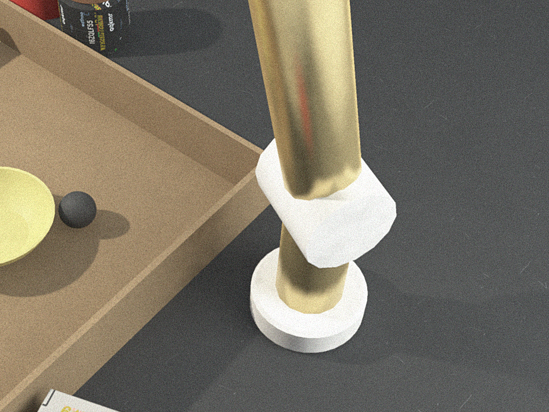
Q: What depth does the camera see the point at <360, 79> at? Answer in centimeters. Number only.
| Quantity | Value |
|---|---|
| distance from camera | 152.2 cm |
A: 152.2
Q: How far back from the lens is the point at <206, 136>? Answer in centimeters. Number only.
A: 131.4
